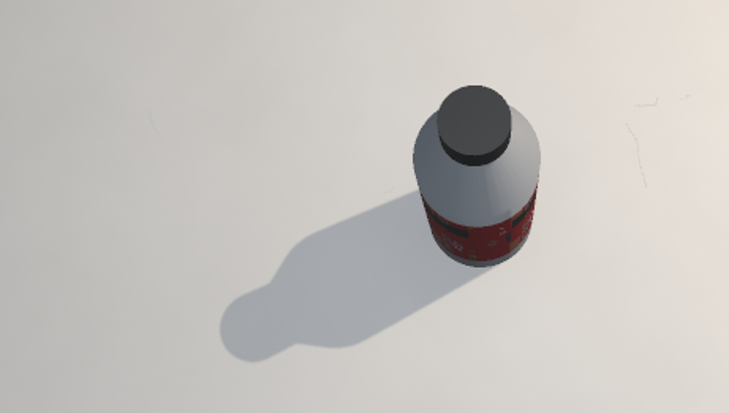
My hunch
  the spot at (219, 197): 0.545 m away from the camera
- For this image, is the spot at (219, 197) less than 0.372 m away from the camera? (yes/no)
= no
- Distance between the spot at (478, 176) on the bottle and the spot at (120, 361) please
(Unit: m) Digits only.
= 0.239
